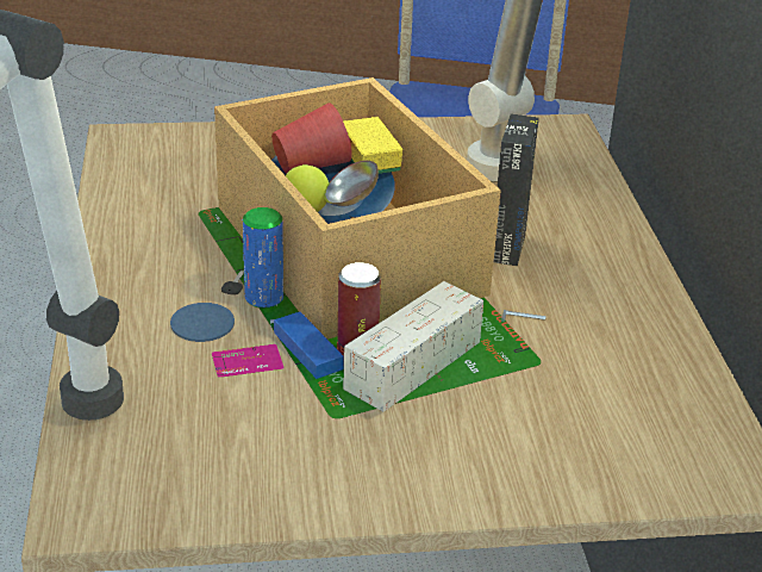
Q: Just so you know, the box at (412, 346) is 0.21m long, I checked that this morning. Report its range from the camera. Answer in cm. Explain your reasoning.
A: Actual size = 21.0 cm (as stated)
Edges: (348, 390), (476, 297)
Size in pixels = sqrt((476 - 348)^2 + (390 - 297)^2) = 158 px
Focal length: about 1280 px
Distance = focal length * actual size / size in pixels = 1280 * 21.0 / 158 = 170.1 cm
